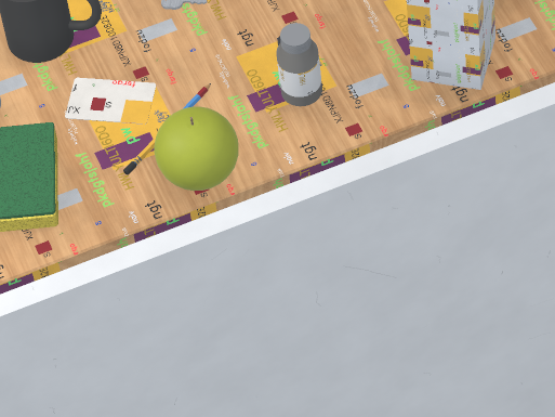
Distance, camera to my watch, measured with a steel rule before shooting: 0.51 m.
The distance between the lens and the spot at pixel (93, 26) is 2.9 m.
